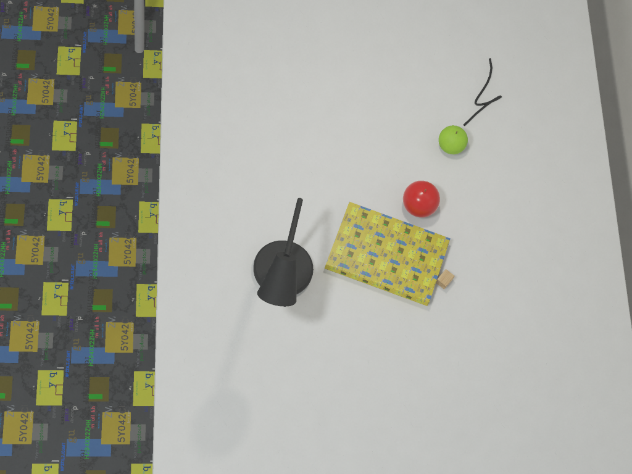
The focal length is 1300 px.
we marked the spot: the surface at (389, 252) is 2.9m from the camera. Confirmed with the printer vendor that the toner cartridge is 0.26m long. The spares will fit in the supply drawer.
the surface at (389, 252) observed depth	2.9m
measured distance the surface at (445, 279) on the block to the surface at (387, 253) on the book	0.14m
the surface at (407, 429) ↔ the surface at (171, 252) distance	0.64m
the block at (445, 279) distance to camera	2.89m
